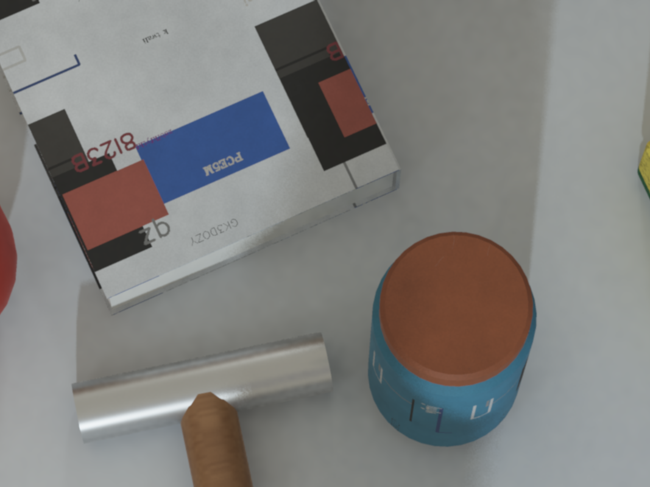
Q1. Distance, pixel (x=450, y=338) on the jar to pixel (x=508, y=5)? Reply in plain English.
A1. Straight line: 0.23 m.

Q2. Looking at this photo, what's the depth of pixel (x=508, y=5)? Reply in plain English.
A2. Approximately 1.46 m.

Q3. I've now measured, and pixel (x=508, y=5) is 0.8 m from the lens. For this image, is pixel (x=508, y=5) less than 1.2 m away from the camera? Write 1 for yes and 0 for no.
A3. 1

